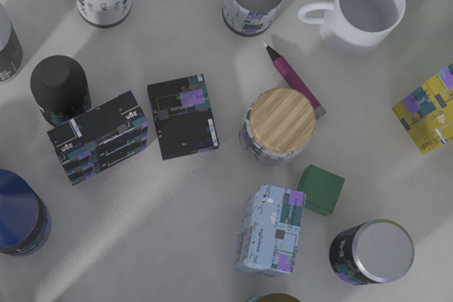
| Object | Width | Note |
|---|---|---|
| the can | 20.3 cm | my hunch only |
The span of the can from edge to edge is 6.4 cm.
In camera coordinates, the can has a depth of 92.7 cm.
